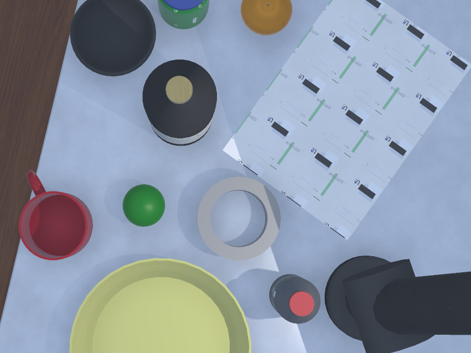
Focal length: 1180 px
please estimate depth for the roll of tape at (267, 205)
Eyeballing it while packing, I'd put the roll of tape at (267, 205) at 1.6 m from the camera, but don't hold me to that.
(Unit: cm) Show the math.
Physical size: about 10.9 cm
Edge pixels: (209, 247), (268, 189)
Size in pixels = sqrt((268 - 209)^2 + (247 - 189)^2) = 83 px
Depth = focal length * physical size / size in pixels = 1180 * 10.9 / 83 = 155.0 cm
